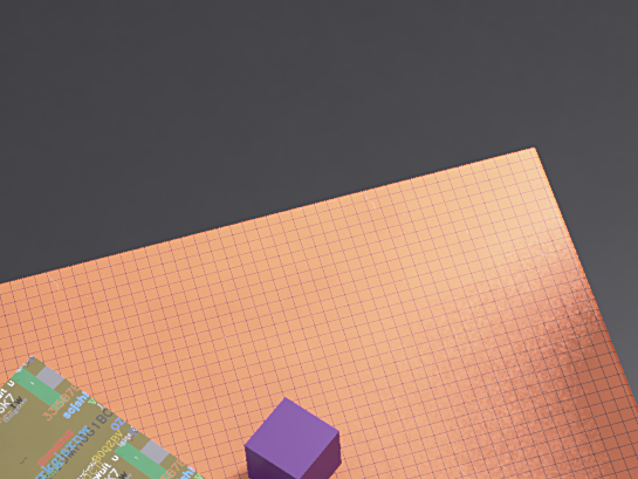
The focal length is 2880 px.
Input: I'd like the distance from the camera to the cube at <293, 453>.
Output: Approximately 188 cm.
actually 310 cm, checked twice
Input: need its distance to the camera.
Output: 310 cm.
